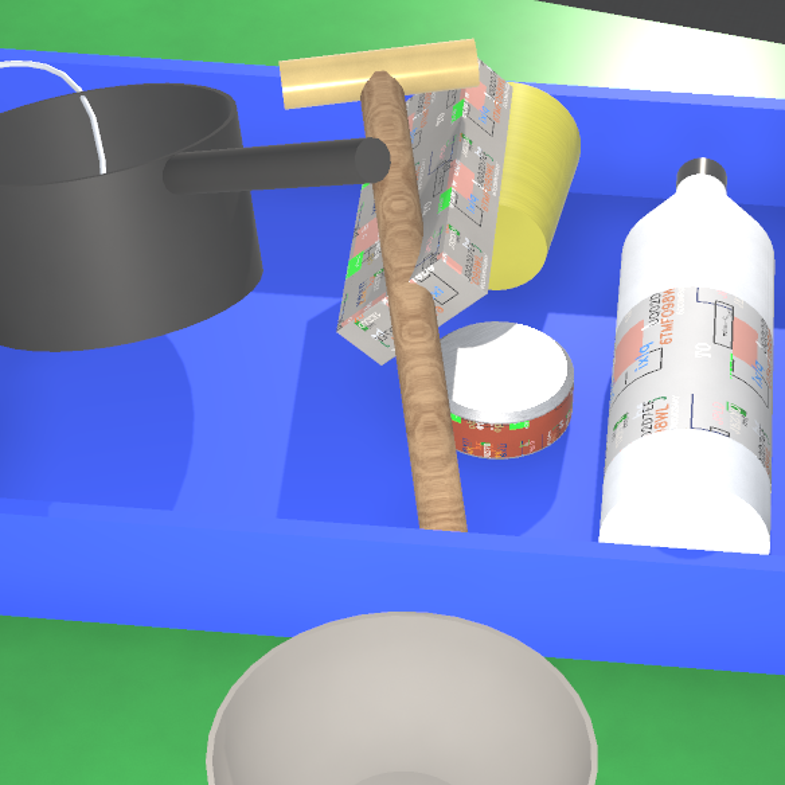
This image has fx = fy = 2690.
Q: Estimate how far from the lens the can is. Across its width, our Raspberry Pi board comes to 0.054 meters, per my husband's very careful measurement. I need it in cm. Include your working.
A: Physical size ≈ 7.0 cm
Edges: (449, 397), (573, 379)
Size in the image = √((573 - 449)² + (397 - 379)²) = 125 px
Depth = focal length · physical size / size in the image = 2690 · 7.0 / 125 = 150.6 cm
